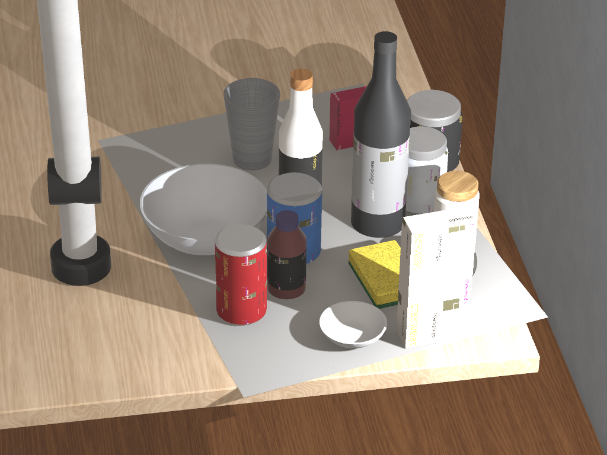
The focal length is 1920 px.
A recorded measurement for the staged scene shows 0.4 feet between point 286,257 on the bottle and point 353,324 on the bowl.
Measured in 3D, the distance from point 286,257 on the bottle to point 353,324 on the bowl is 0.4 feet.
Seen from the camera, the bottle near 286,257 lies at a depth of 8.1 feet.
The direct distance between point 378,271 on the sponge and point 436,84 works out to 6 feet.
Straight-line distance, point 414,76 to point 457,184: 1.5 feet.
